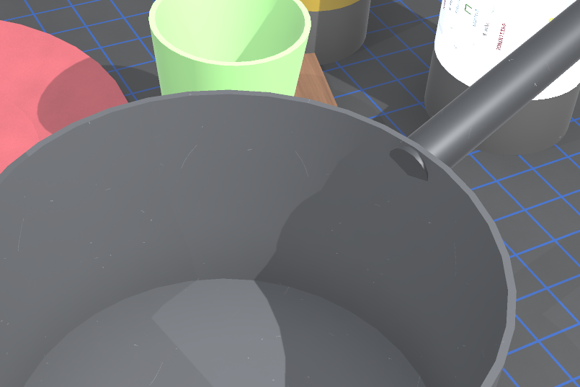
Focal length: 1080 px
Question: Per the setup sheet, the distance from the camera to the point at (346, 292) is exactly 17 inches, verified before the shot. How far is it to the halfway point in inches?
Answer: 8.5 inches

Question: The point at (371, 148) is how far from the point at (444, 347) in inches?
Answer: 3 inches

